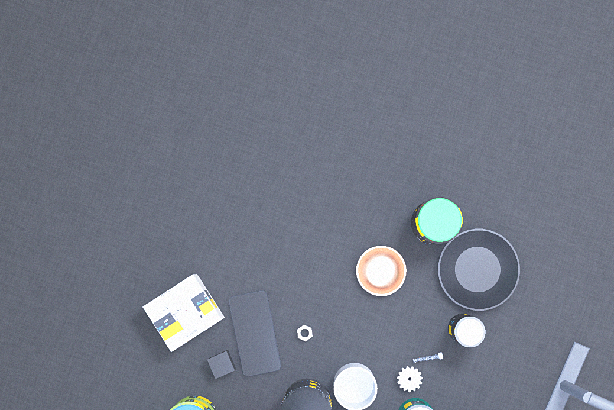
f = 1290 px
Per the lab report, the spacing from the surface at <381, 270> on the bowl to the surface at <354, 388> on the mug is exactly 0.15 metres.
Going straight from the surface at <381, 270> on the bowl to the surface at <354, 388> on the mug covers 0.15 metres.
